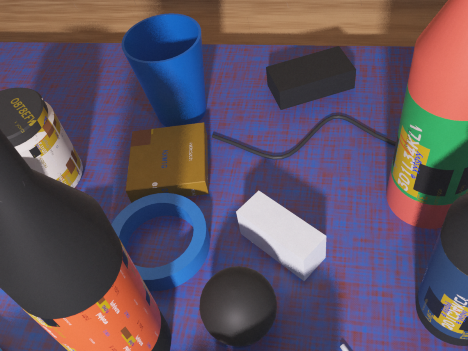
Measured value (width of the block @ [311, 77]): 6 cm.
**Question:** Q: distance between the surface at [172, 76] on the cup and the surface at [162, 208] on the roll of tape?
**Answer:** 15 cm

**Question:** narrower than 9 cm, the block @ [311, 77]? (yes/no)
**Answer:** yes

